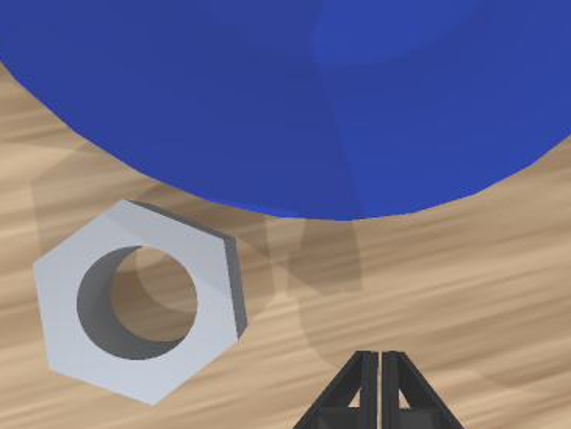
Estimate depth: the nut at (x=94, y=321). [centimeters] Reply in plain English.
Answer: The nut at (x=94, y=321) sits 13.6 cm from the camera.
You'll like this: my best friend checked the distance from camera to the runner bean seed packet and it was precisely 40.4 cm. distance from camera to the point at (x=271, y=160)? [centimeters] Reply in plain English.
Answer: The depth of the point at (x=271, y=160) is 13.4 cm.
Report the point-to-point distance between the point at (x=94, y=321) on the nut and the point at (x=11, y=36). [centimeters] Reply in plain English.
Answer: The Euclidean distance from the point at (x=94, y=321) on the nut to the point at (x=11, y=36) measures 6.2 cm.
